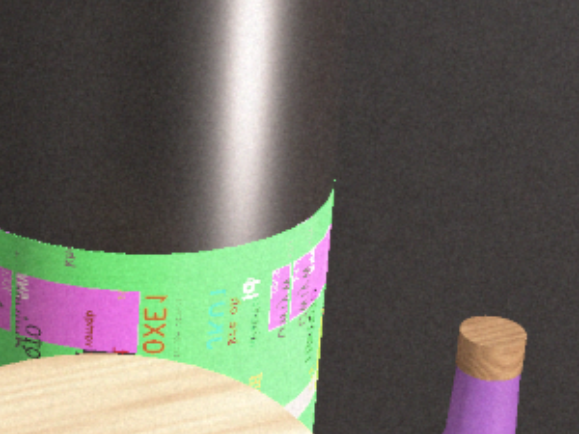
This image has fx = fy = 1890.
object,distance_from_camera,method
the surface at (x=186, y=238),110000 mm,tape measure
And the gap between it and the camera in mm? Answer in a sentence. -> It looks closer to 372 mm, so I'd double-check that 110000 mm.
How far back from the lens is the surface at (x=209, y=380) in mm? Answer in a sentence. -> It's 350 mm away.
